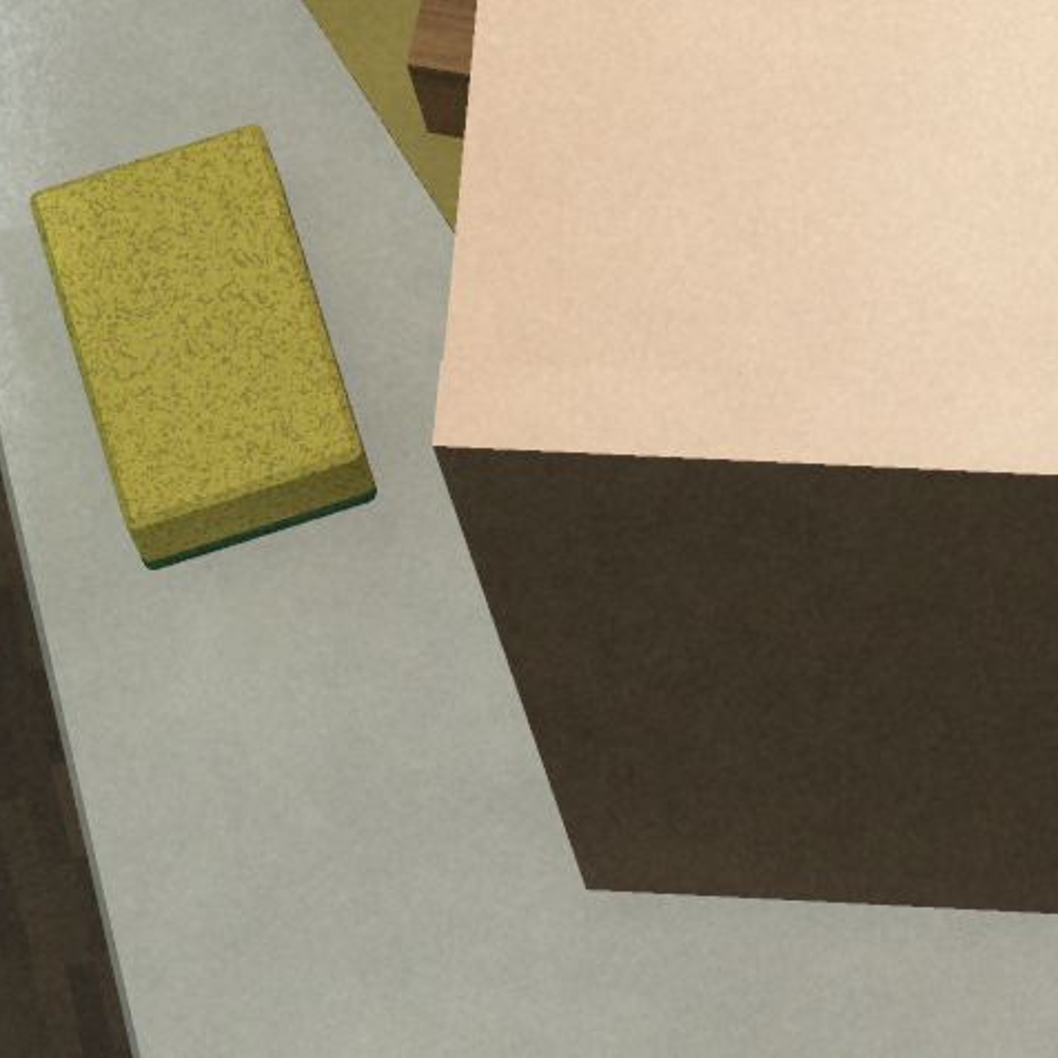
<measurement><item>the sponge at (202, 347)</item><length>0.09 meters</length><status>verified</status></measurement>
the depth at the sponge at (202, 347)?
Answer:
About 1.75 meters.
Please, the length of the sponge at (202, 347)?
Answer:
0.09 meters.
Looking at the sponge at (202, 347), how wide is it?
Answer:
About 0.06 meters.
